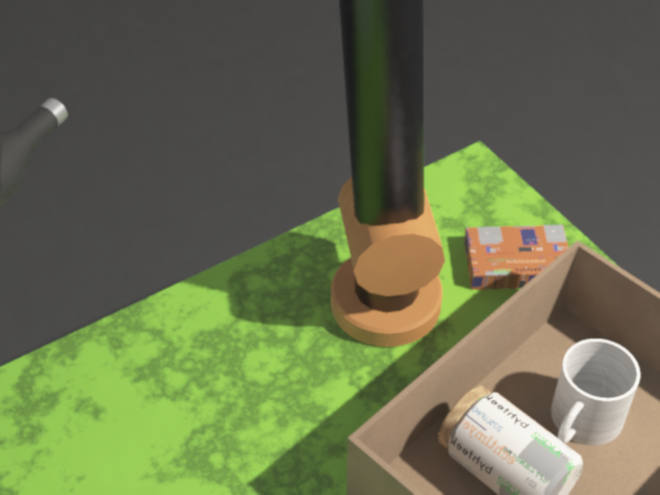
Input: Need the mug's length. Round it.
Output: 0.12 m
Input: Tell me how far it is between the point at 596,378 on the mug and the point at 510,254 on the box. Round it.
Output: 0.21 m
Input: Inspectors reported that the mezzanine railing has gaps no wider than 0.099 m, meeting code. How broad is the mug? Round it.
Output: 0.08 m
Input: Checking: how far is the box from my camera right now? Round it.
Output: 1.46 m
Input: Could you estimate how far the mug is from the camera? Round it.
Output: 1.34 m
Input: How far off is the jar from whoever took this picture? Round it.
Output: 1.2 m
